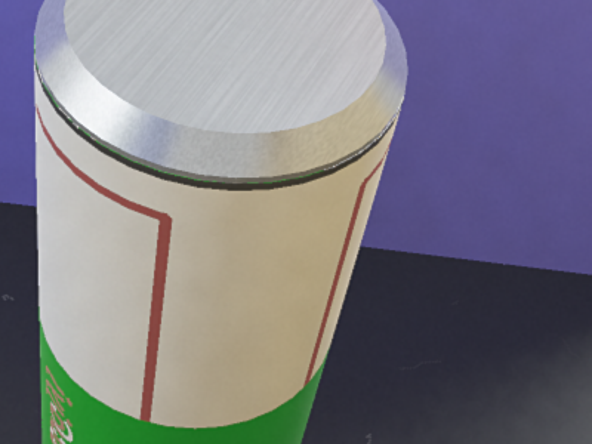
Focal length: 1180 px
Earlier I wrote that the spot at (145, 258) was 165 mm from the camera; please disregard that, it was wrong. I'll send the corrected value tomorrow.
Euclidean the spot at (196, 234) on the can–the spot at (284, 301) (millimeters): 23
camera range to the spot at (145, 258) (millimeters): 164
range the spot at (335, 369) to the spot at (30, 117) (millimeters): 98
